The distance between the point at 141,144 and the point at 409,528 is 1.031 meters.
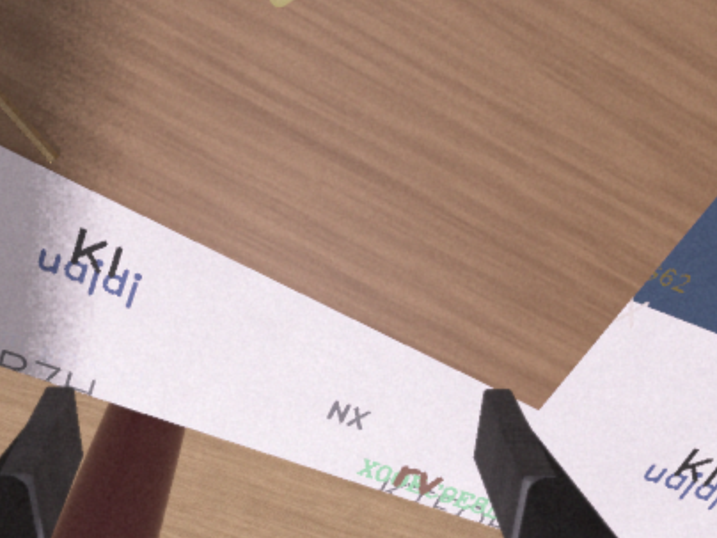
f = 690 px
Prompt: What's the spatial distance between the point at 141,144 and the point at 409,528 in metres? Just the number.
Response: 1.031

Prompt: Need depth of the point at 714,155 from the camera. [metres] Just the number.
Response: 0.275

